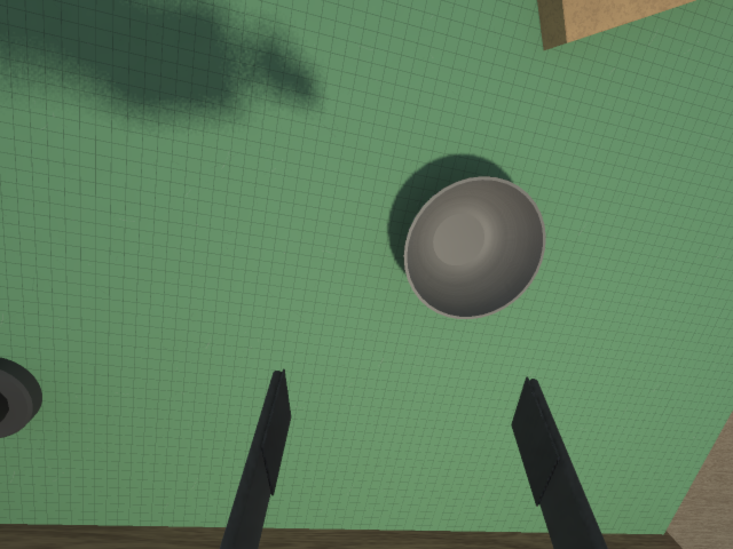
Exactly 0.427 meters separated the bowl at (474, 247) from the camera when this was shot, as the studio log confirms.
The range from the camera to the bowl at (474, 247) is 0.427 meters.
